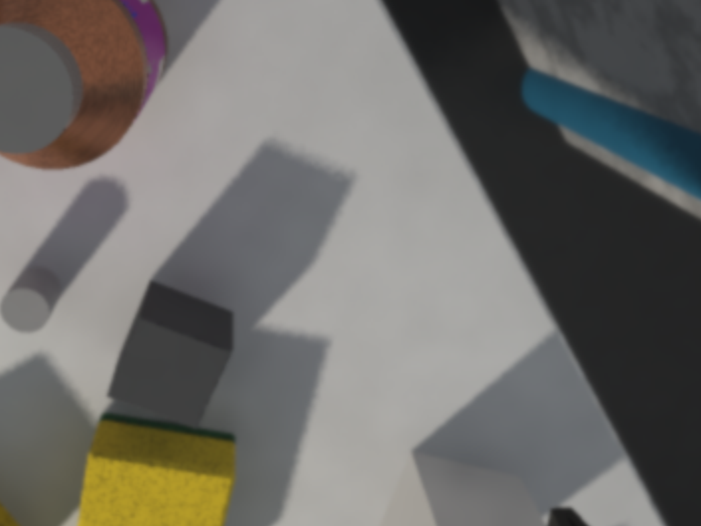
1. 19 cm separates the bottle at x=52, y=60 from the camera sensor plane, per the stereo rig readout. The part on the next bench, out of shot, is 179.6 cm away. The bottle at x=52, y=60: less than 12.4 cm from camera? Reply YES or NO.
NO.
